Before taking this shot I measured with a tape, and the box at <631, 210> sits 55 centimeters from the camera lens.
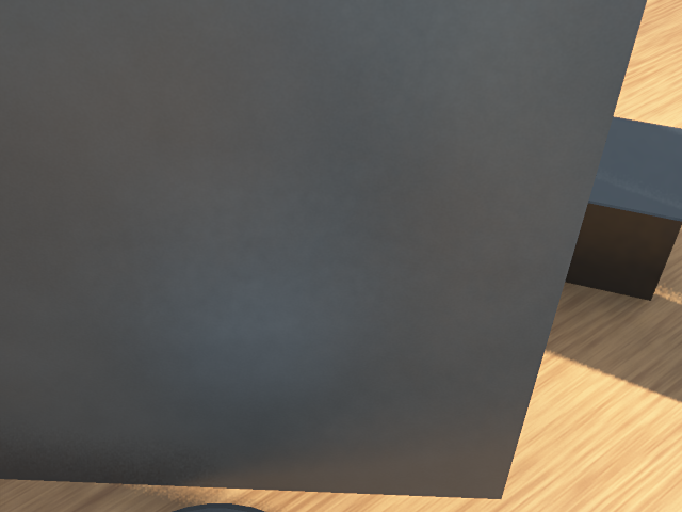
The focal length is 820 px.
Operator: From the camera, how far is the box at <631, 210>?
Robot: 55 centimeters
